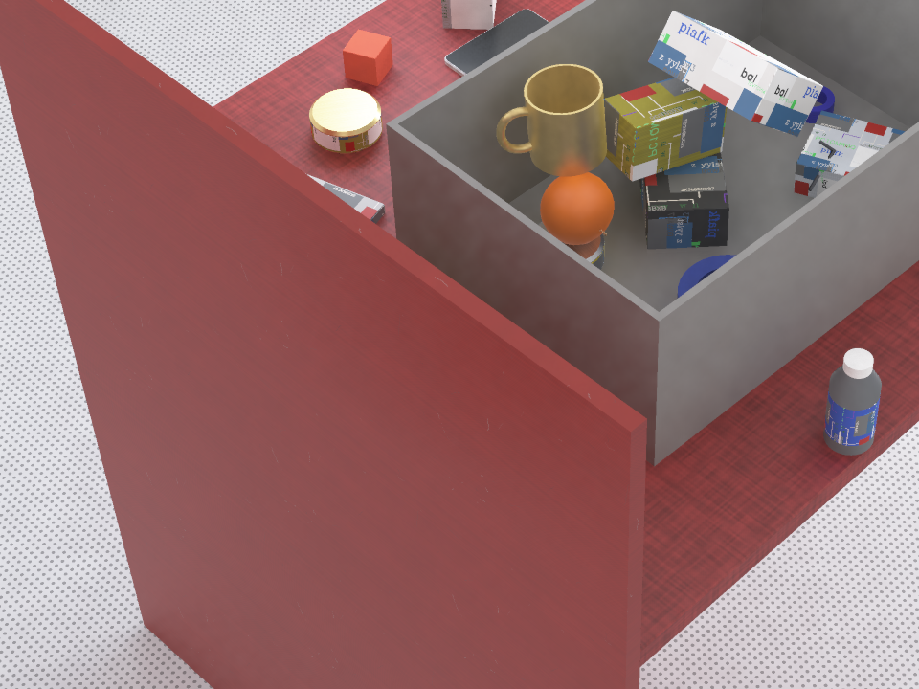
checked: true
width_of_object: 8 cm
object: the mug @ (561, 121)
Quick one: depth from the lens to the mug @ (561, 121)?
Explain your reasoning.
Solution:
Actual size = 8.0 cm (your figure)
Edge pixels: (525, 97), (606, 142)
Apparent size = √((606 − 525)² + (142 − 97)²) = 93 px
Focal length ≈ 2200 px
Depth = focal length × actual size / apparent size = 2200 × 8.0 / 93 = 189.2 cm
